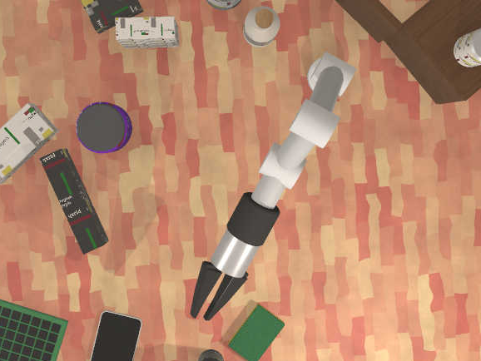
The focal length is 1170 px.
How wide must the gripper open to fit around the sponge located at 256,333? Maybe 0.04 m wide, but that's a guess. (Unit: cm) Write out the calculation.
Distance ≈ 213.7 cm
Edges: (242, 323), (270, 344)
Size in pixels = √((270 − 242)² + (344 − 323)²) = 35 px
Actual size = distance × size in pixels ÷ focal length = 213.7 × 35 ÷ 1170 = 6.4 cm
